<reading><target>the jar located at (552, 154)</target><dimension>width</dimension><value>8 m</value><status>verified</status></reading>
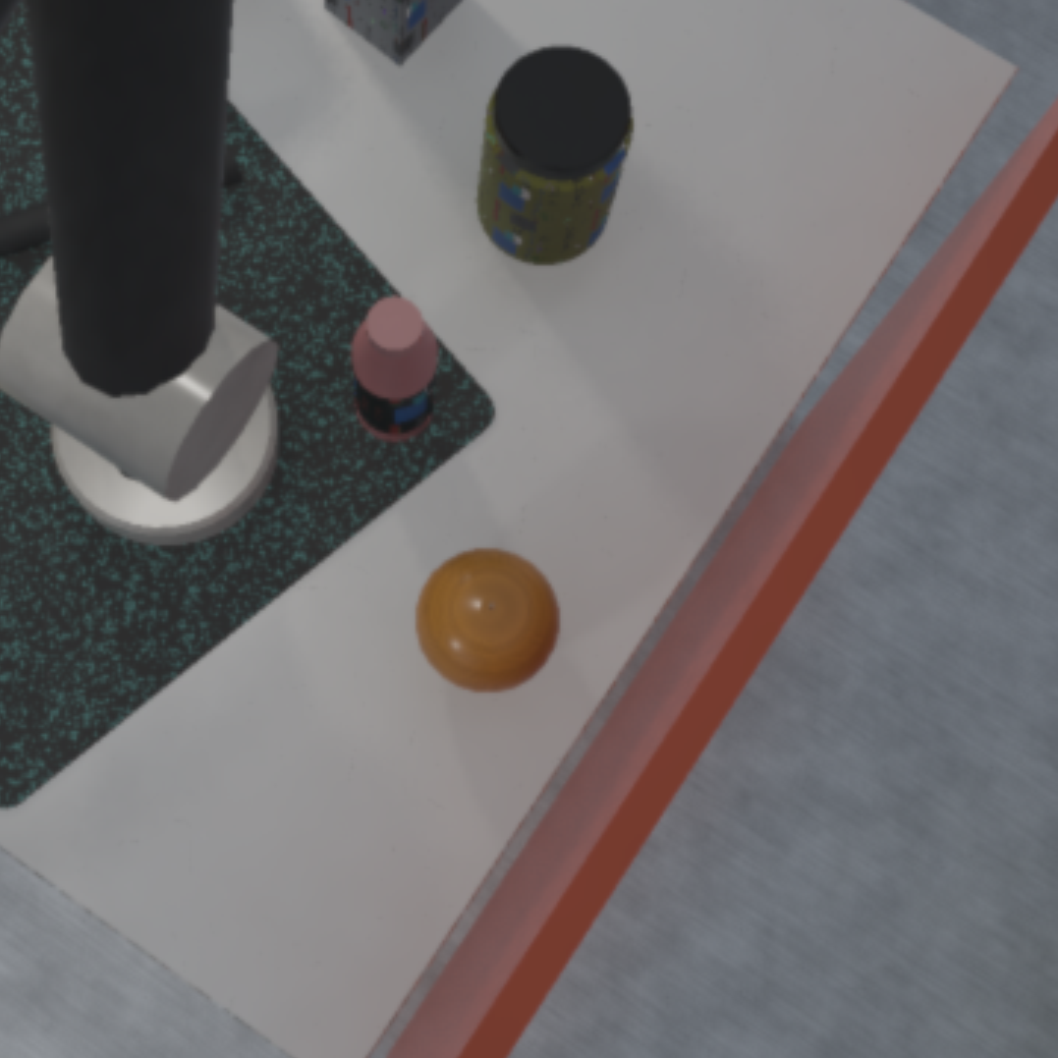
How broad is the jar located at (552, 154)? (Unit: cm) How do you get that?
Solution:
8 m can't be right, so I'll go by the picture.
Distance ≈ 97.4 cm
Opposite edges: (485, 136), (621, 175)
Span in pixels = sqrt((621 - 485)^2 + (175 - 136)^2) = 141 px
Focal length ≈ 1730 px
Actual span = distance * span in pixels / focal length = 97.4 * 141 / 1730 = 7.9 cm
